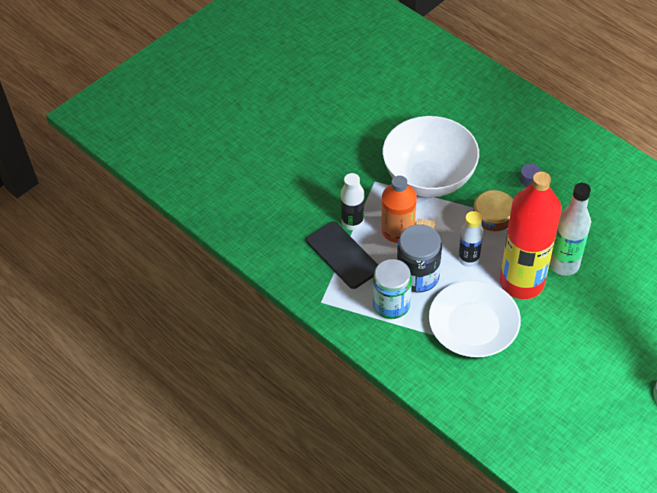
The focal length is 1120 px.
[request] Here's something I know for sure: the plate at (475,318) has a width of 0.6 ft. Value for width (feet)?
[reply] 0.6
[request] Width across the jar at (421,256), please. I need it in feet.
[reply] 0.3
